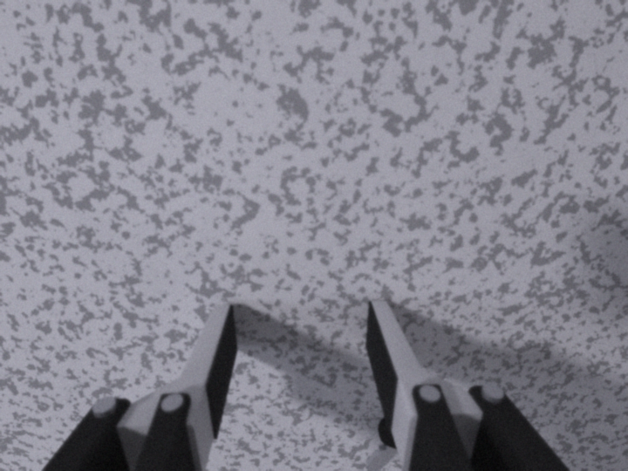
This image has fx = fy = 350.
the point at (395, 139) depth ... 10 centimeters
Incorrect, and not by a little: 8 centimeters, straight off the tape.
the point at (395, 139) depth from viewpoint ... 8 centimeters
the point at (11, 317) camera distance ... 10 centimeters
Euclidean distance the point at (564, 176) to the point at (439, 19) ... 5 centimeters
